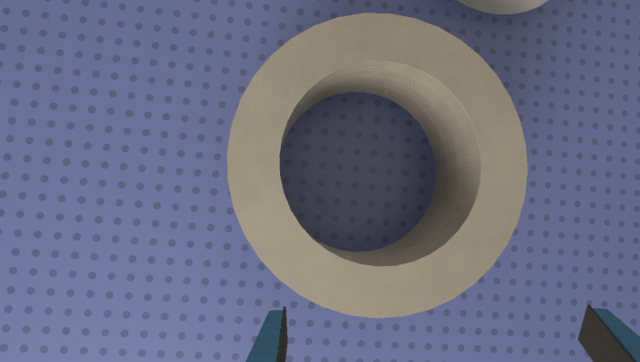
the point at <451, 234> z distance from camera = 17 centimetres.
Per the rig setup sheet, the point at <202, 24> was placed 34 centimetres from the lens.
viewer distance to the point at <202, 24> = 34 centimetres.
